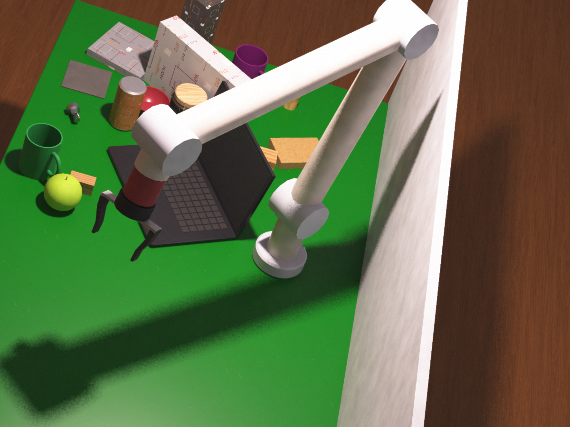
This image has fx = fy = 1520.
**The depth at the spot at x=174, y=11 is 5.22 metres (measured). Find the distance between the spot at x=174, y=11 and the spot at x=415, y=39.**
2.29 metres

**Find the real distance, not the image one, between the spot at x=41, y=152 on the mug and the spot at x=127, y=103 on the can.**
0.29 metres

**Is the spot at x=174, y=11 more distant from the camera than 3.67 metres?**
yes

